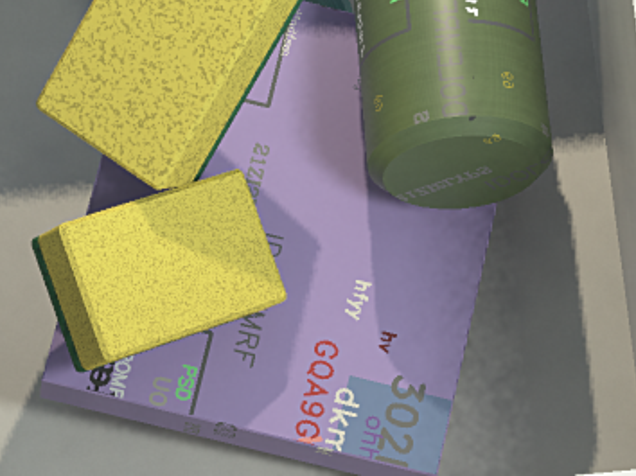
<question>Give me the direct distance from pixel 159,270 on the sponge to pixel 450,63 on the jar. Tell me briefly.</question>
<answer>Around 0.15 m.</answer>
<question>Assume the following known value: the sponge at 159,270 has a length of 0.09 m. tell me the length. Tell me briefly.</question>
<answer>0.09 m end to end.</answer>
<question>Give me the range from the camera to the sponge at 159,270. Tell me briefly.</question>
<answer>That's 1.33 m.</answer>
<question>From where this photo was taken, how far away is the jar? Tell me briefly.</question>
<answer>1.34 m.</answer>
